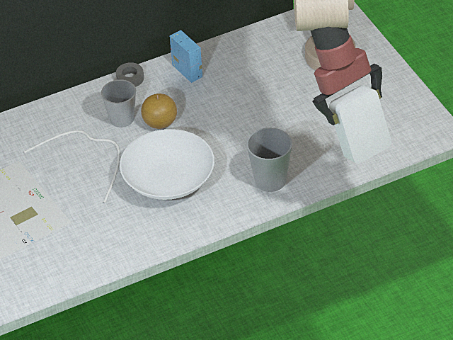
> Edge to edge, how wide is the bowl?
roughly 18 cm
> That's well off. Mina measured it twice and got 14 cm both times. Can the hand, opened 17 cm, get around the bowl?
yes
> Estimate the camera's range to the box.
roughly 261 cm
